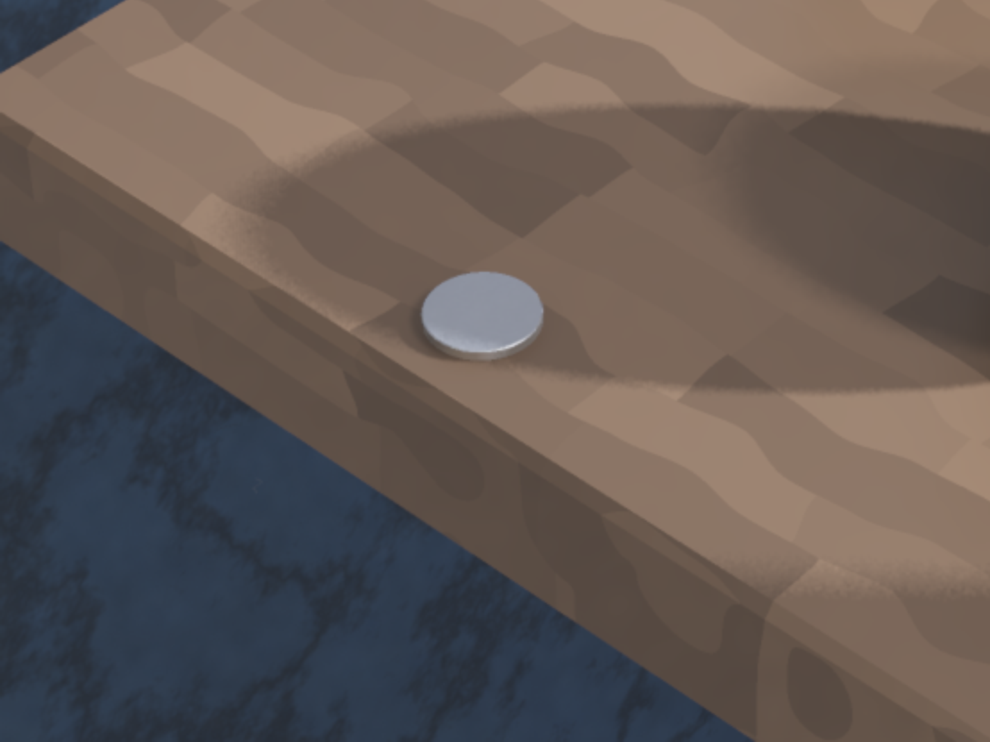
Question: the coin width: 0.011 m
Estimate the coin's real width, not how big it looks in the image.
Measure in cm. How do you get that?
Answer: True size ≈ 1.1 cm (as stated)
There's nothing to calculate: the width is 1.1 cm.
